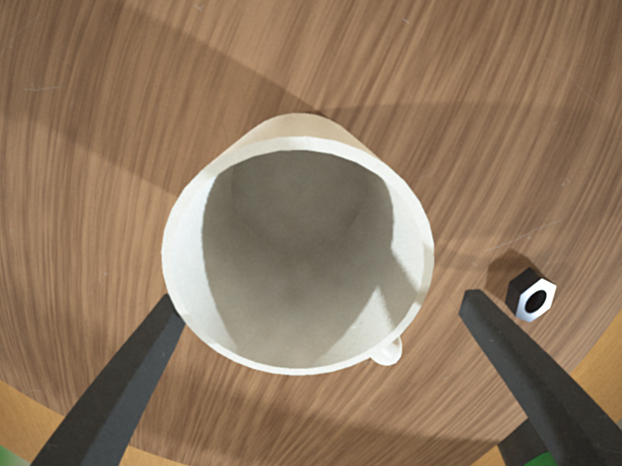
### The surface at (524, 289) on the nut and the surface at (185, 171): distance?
8.7 inches.

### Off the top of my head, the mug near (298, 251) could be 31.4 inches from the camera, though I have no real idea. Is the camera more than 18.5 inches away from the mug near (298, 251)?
Nope.

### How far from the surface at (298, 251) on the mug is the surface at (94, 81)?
5.9 inches.

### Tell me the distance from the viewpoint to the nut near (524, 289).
7.3 inches.

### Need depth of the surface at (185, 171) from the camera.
6.5 inches.

